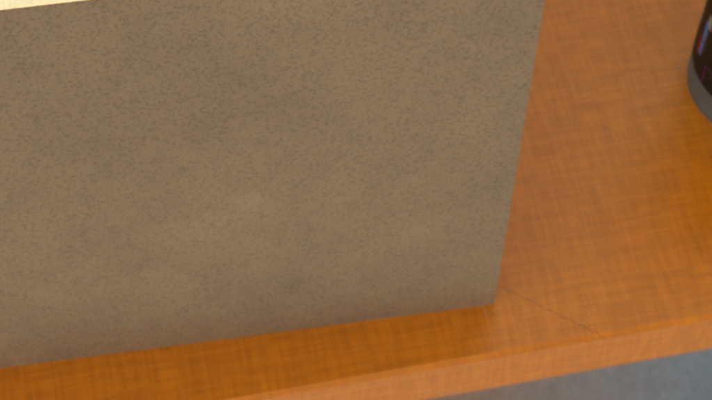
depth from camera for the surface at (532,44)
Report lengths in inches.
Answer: 23.5in.
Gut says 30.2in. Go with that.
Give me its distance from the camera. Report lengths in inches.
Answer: 23.5in.
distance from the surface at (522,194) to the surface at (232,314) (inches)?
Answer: 5.1in.
